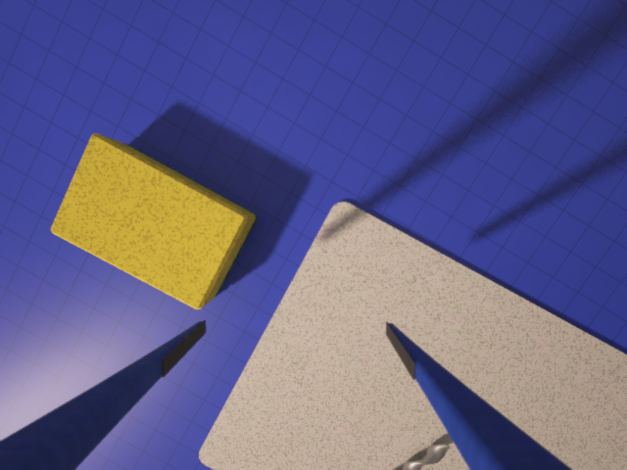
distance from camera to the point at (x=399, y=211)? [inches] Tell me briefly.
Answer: 6.4 in, roughly.
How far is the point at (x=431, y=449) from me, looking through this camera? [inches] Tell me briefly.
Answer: Roughly 6.7 in from the viewpoint.
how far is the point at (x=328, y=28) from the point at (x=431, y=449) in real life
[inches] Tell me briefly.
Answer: 11.7 in
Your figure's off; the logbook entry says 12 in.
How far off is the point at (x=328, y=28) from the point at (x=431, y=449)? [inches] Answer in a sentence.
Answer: The stated value is 12 in.
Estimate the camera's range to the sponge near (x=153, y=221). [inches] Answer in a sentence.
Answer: That's 5.7 in.
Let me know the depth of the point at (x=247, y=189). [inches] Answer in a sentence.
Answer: The depth is 6.6 in.
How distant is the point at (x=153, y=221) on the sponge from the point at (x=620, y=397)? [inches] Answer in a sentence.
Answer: I get 13.5 in.
